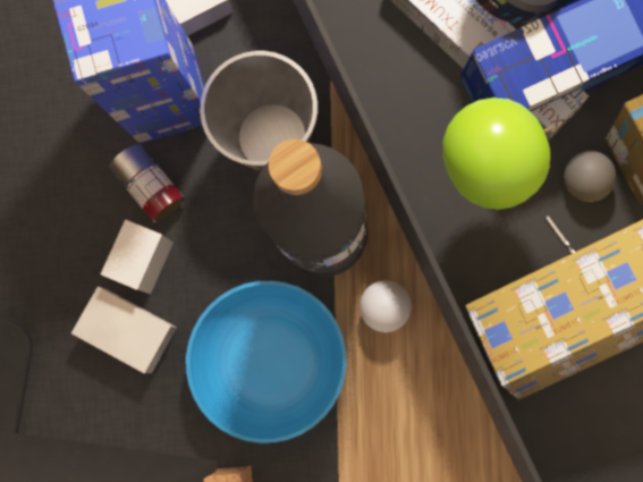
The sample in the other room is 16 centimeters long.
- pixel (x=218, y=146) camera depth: 82 centimeters
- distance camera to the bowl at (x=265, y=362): 90 centimeters
